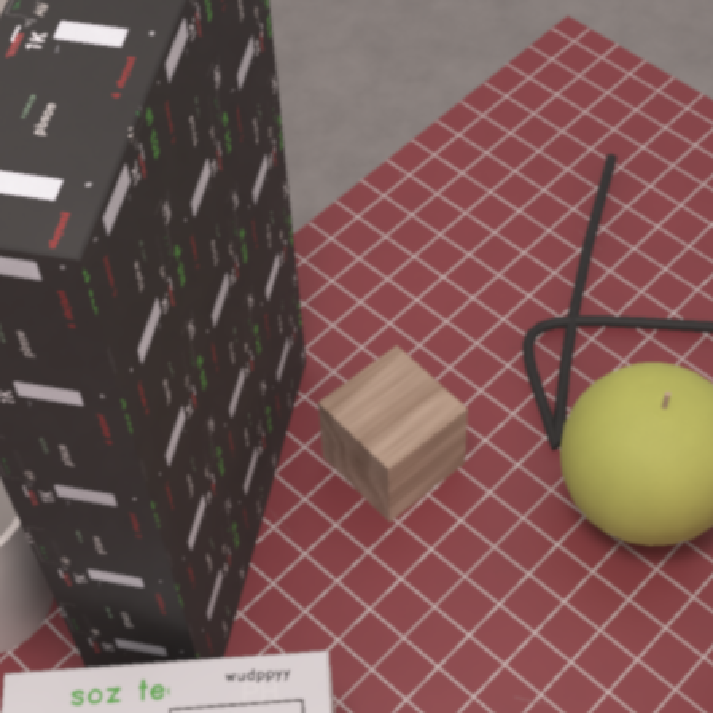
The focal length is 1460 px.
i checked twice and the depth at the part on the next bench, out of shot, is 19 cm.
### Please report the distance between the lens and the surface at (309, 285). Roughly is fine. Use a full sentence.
In camera coordinates, the surface at (309, 285) has a depth of 77 cm.

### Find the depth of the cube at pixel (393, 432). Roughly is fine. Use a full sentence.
The camera sees the cube at pixel (393, 432) at a depth of 66 cm.

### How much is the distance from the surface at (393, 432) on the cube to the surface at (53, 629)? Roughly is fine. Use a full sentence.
Going straight from the surface at (393, 432) on the cube to the surface at (53, 629) covers 18 cm.

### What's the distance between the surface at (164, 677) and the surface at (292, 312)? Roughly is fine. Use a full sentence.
Measured in 3D, the distance from the surface at (164, 677) to the surface at (292, 312) is 19 cm.

